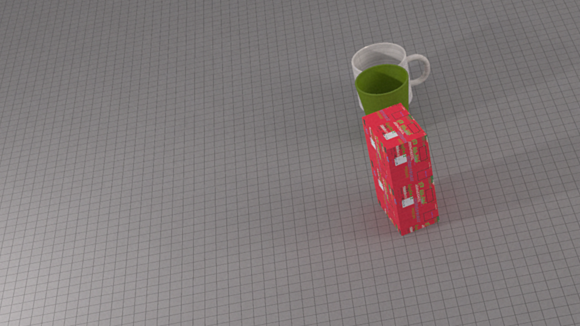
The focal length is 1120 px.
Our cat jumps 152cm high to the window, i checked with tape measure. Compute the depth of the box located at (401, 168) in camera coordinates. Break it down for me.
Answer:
Real size ≈ 18.4 cm
Edge pixels: (390, 106), (414, 230)
Apparent size = √((414 - 390)² + (230 - 106)²) = 126 px
Distance from the camera = focal length × real size / apparent size = 1120 × 18.4 / 126 = 163.6 cm
